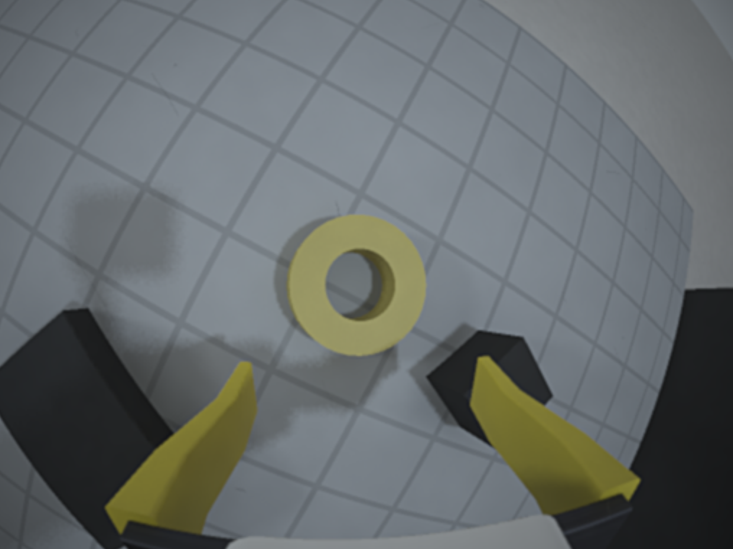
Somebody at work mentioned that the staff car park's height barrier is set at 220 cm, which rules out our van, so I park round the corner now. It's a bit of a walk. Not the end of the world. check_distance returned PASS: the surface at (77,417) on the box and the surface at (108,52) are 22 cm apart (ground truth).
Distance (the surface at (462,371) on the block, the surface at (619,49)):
243.1 cm
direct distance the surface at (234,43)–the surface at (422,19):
13.9 cm
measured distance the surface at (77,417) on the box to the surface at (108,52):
22 cm
